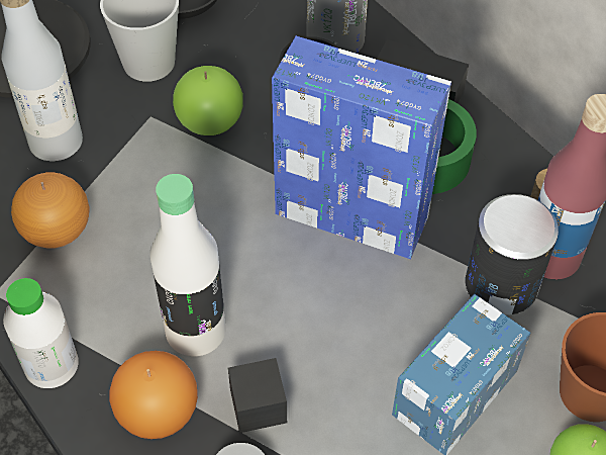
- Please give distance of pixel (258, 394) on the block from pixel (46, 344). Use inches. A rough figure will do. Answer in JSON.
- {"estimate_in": 8}
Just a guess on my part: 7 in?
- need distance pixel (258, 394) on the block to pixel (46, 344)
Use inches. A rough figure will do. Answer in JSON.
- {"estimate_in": 8}
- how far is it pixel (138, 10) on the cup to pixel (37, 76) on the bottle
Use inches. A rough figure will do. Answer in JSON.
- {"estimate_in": 8}
